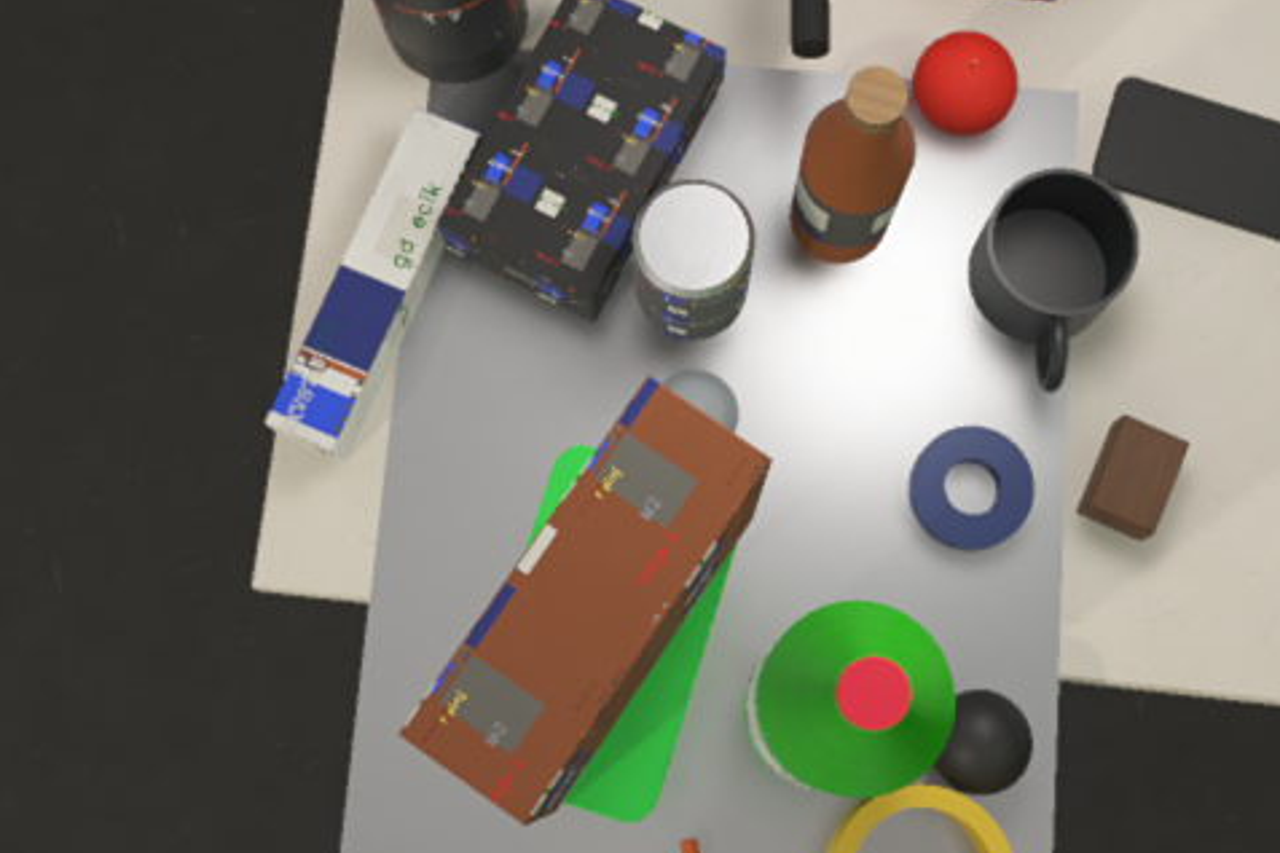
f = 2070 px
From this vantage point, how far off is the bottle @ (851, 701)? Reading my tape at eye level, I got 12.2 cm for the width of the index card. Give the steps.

True size ≈ 9.4 cm
Endpoints: (780, 777), (926, 631)
Size in the image = √((926 − 780)² + (777 − 631)²) = 206 px
Depth = focal length × true size ÷ size in the image = 2070 × 9.4 ÷ 206 = 94.5 cm
